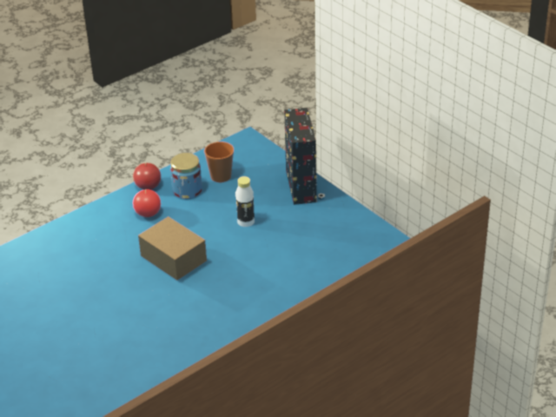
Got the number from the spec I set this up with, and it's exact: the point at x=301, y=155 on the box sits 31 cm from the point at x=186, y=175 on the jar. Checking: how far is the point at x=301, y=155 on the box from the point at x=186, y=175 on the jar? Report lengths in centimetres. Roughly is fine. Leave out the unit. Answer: 31
